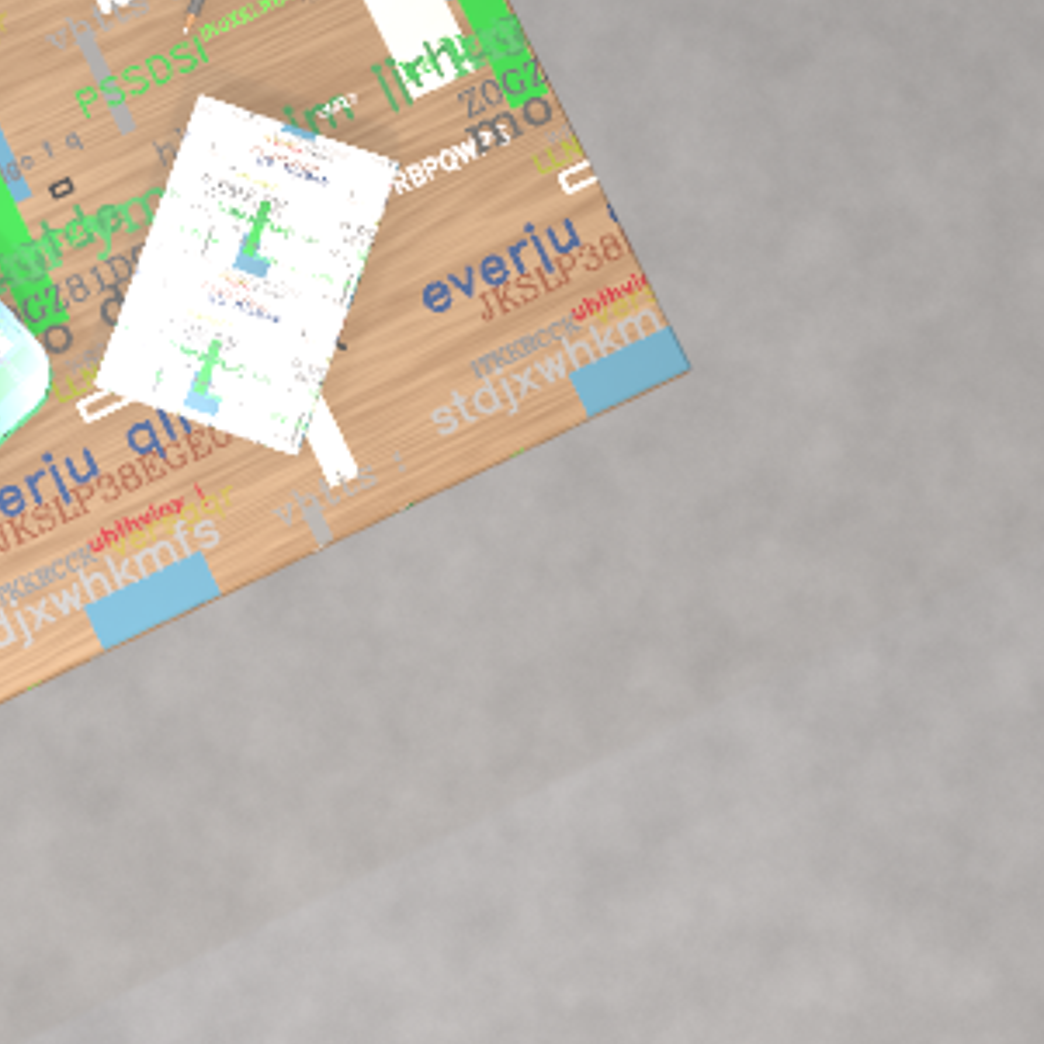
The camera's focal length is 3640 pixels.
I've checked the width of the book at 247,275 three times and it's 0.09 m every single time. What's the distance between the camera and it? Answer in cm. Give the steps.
Real size ~ 9.0 cm, as given
Edge pixels: (149, 240), (348, 310)
Size in the image = sqrt((348 - 149)**2 + (310 - 240)**2) = 211 px
Depth = focal length * real size / size in the image = 3640 * 9.0 / 211 = 155.3 cm
